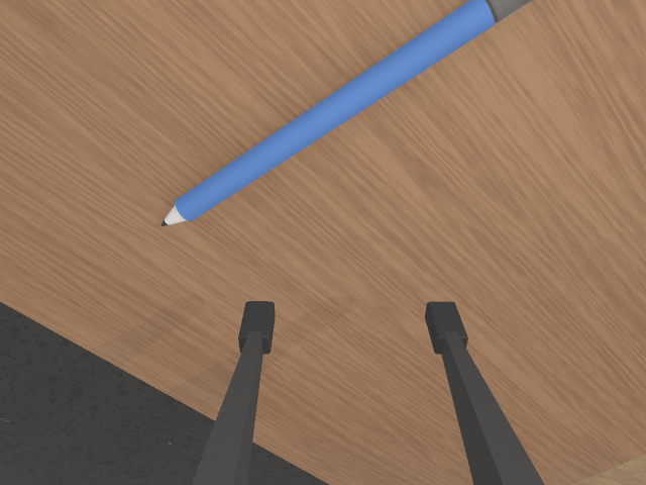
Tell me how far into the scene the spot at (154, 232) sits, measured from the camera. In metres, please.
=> 0.183
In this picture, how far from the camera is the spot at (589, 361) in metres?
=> 0.22
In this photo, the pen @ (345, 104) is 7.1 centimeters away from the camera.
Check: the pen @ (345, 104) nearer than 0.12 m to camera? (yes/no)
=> Yes
